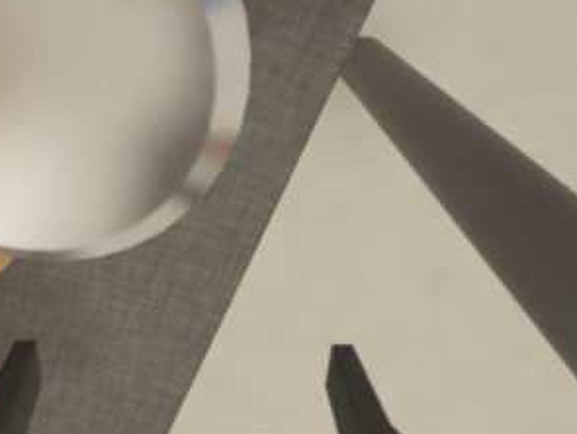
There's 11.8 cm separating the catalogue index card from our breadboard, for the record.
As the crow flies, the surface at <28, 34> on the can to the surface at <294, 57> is 14.6 cm.
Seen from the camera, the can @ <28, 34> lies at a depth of 6.5 cm.
